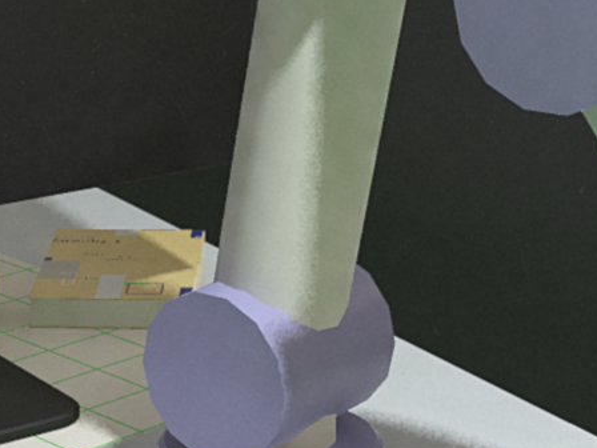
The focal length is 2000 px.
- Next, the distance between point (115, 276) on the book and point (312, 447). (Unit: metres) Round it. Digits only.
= 0.41
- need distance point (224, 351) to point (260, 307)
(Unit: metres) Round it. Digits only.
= 0.03
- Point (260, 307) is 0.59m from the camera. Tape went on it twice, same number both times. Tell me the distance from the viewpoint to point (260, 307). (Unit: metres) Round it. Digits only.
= 0.59
